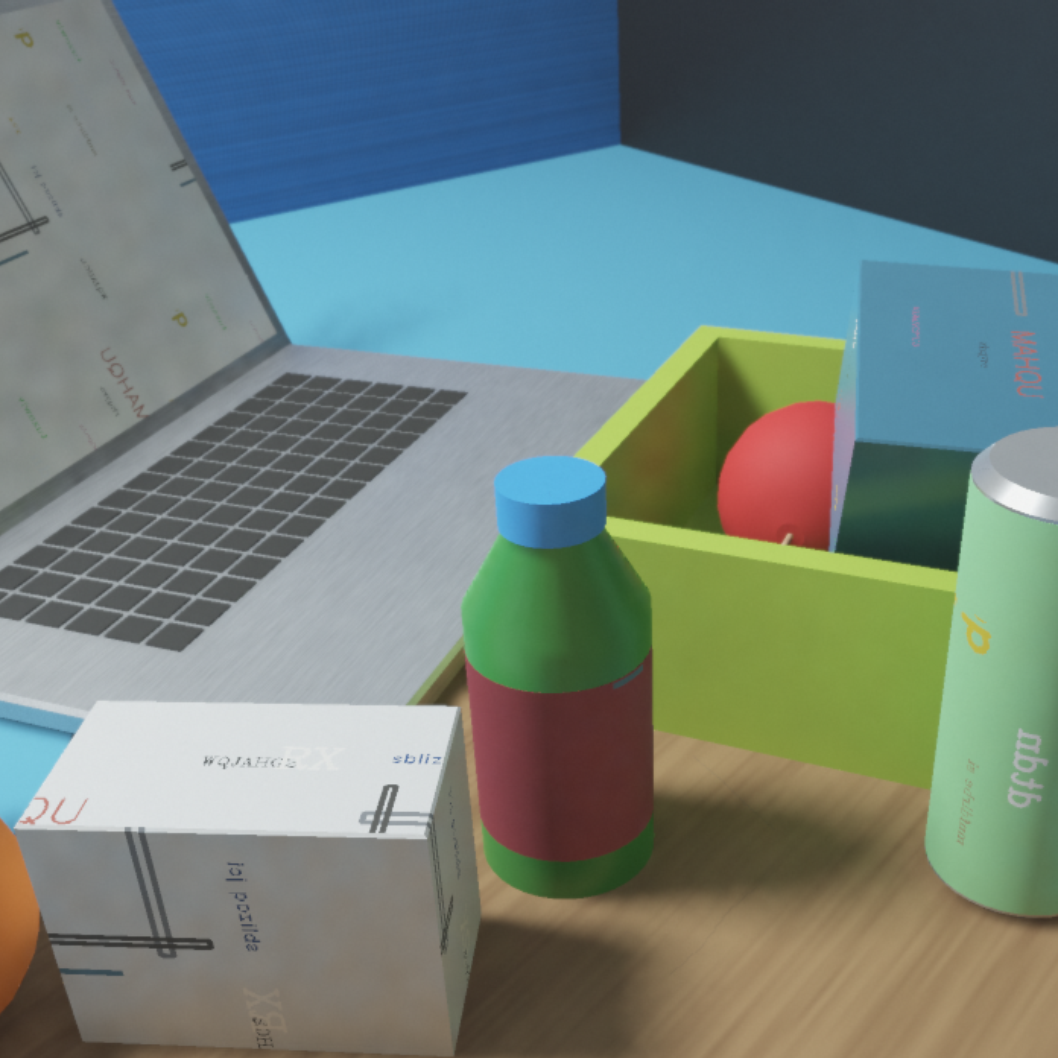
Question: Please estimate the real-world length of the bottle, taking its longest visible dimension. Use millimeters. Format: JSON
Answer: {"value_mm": 133}

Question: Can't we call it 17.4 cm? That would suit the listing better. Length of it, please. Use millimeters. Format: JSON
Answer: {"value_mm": 133}

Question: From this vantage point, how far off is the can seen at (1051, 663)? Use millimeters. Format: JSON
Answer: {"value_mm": 345}

